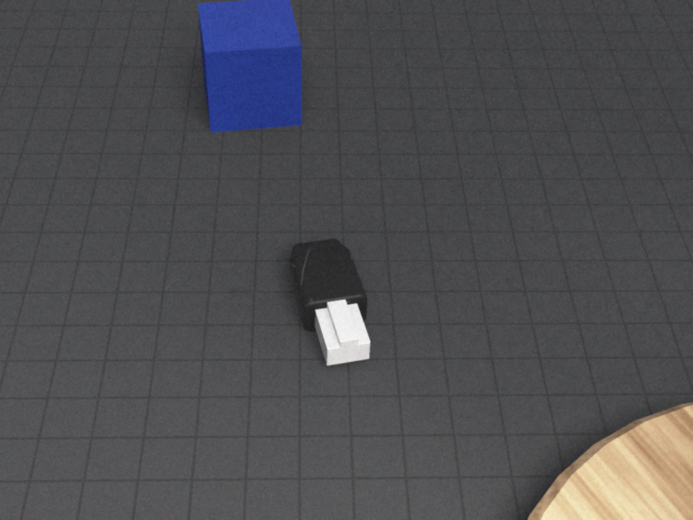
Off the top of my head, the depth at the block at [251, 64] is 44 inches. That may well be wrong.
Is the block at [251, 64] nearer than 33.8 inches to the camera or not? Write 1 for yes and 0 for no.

1

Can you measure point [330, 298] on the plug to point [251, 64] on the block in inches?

3.8

